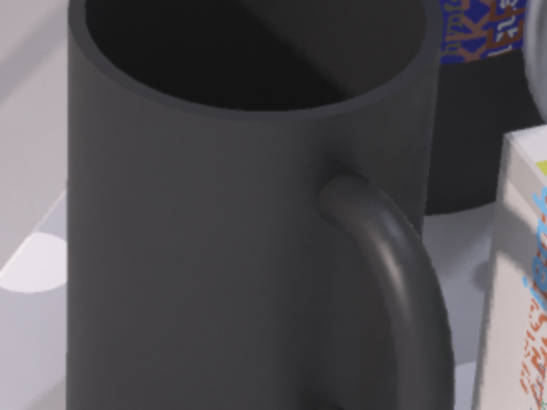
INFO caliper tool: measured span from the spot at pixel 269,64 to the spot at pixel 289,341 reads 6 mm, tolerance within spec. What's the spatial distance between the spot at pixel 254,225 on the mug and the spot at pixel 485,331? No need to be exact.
They're about 7 cm apart.
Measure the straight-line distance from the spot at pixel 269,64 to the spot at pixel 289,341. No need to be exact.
It looks closer to 6 cm, so I'd double-check that 6 mm.
